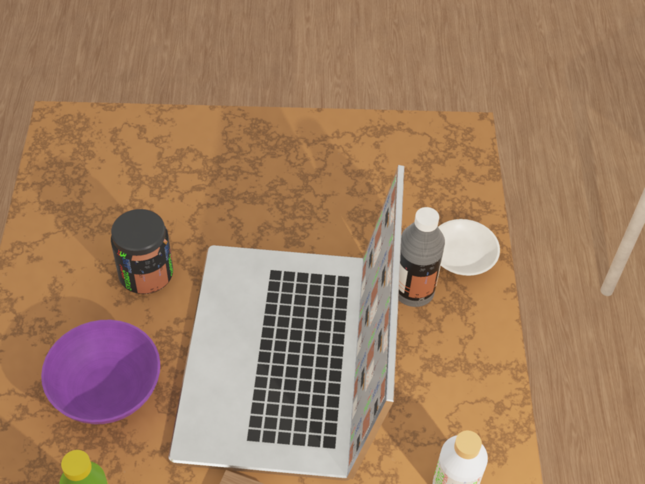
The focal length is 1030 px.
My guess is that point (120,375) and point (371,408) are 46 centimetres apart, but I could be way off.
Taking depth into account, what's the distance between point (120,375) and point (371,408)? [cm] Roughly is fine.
36 centimetres
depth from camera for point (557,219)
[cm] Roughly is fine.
247 centimetres
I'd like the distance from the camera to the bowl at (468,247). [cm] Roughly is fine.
149 centimetres
